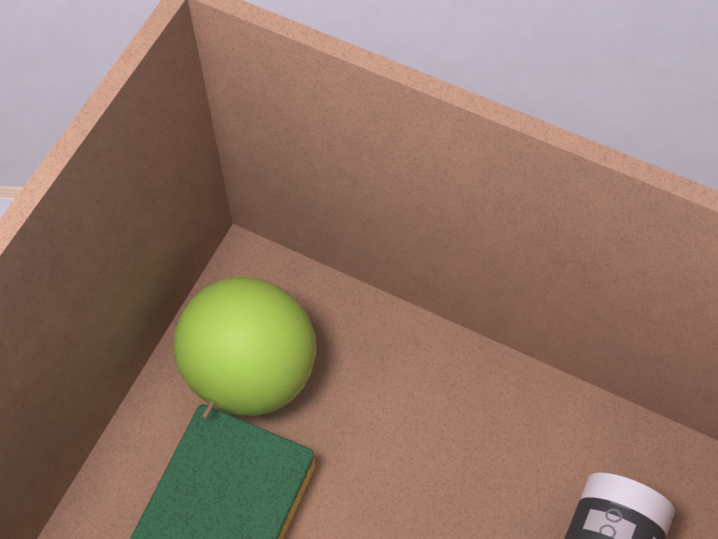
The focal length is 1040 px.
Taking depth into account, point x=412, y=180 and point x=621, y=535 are 21.3 cm apart.
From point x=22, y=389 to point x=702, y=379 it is 35 cm.
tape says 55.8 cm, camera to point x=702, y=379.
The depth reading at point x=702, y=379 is 55.8 cm.
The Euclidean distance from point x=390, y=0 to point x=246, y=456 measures 55.3 cm.
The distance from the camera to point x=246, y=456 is 57.8 cm.
